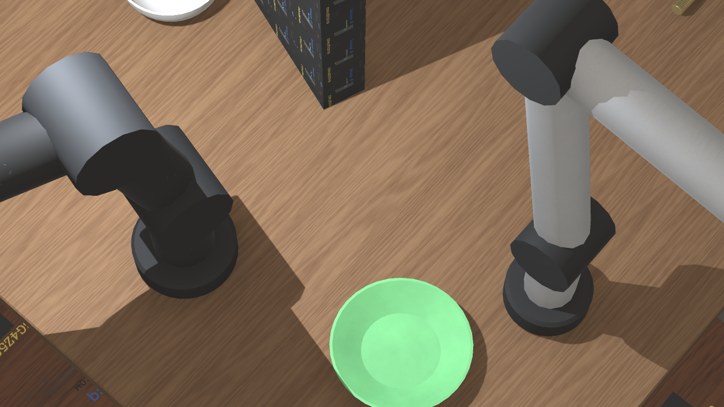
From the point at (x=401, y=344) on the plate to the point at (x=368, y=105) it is 0.3 m.
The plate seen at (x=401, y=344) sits 1.76 m from the camera.
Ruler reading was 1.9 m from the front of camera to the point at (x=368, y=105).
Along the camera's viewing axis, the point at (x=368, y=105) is 1.9 m out.
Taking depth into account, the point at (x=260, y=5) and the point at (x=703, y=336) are 1 m apart.
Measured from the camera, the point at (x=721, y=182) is 1.32 m away.
